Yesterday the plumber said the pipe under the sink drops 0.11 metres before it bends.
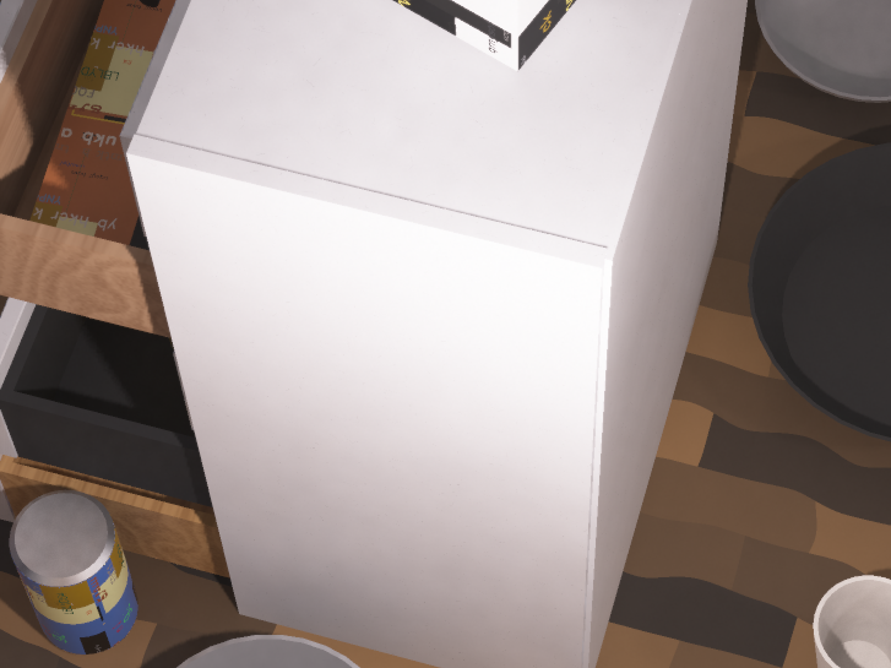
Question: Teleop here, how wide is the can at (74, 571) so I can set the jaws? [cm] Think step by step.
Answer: Depth ≈ 167.1 cm
Endpoints: (26, 588), (124, 556)
Size in the image = √((124 − 26)² + (588 − 556)²) = 103 px
Focal length ≈ 2670 px
Real size = depth × size in the image / focal length = 167.1 × 103 / 2670 = 6.4 cm
